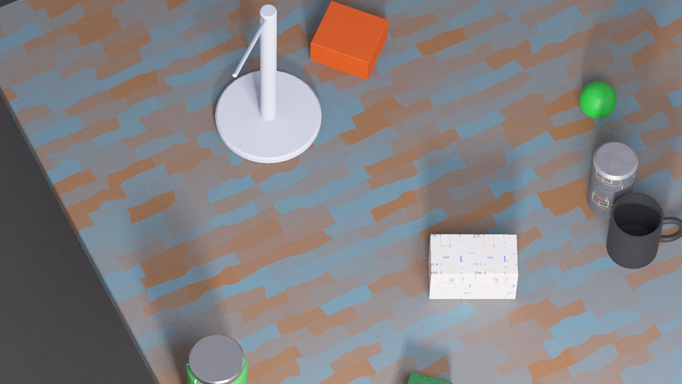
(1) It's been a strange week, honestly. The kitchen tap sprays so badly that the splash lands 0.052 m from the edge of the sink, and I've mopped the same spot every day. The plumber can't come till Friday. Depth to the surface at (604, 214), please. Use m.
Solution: 5.2 m
